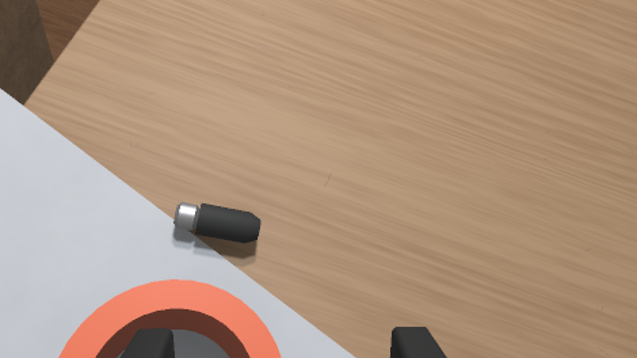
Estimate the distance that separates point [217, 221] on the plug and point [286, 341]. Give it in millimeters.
81

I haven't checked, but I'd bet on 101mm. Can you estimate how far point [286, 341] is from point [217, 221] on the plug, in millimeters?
81

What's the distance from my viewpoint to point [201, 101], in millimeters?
345

